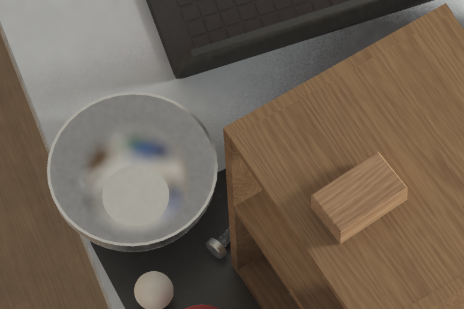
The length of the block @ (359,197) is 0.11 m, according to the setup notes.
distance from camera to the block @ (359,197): 4.49 m
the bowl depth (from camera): 5.02 m
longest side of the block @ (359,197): 0.11 m
